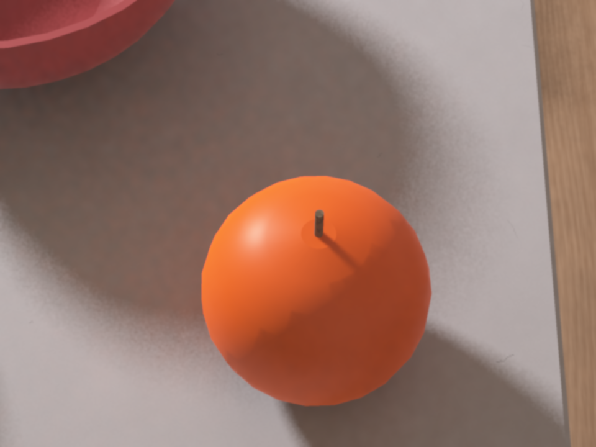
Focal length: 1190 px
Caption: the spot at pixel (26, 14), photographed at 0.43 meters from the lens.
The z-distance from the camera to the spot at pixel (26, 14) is 0.43 meters.
